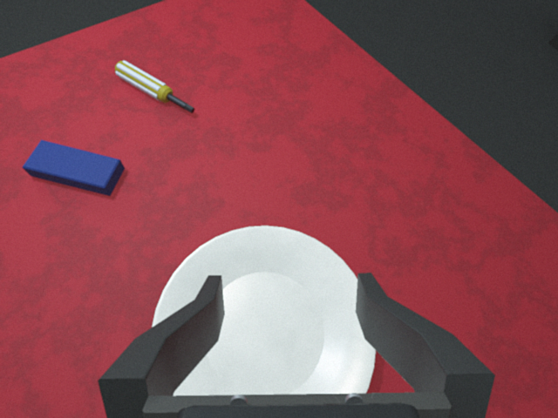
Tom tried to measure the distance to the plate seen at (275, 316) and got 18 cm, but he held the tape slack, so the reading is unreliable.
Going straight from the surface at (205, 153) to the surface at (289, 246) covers 14.8 cm.
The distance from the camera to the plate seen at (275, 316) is 31.5 cm.
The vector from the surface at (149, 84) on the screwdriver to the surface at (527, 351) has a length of 48.6 cm.
